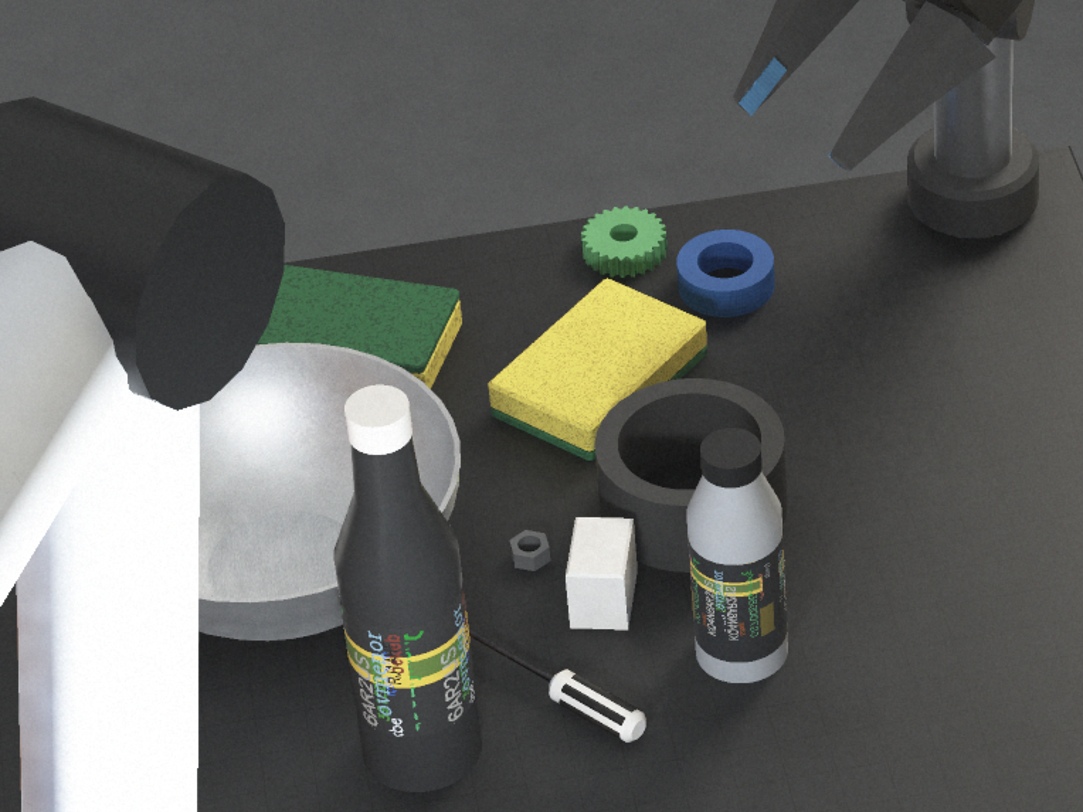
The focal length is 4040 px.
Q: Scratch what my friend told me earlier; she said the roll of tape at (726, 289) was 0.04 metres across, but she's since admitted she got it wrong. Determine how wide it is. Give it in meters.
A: Roughly 0.05 metres.
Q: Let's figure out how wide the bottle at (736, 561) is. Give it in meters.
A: Maybe 0.05 metres.
